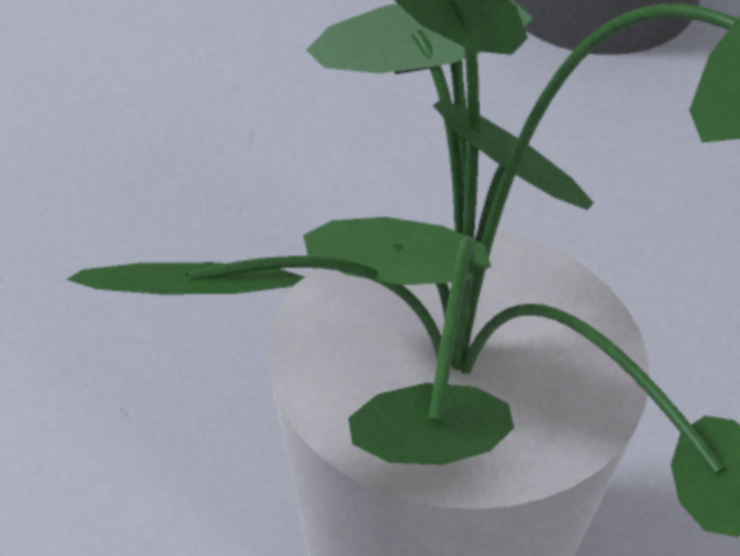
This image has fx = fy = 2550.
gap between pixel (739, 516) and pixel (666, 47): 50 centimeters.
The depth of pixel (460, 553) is 83.4 centimeters.
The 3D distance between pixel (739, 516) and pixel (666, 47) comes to 50 centimeters.
